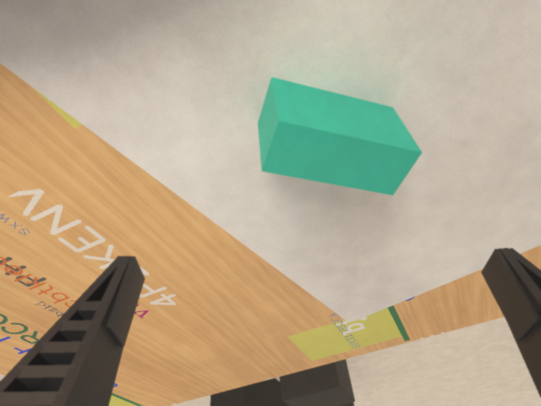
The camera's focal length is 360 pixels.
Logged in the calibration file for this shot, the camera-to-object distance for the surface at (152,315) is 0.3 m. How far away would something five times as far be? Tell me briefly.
That comes to 1.5 m.

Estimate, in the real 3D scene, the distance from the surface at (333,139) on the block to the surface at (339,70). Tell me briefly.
The surface at (333,139) on the block and the surface at (339,70) are 0.042 m apart.

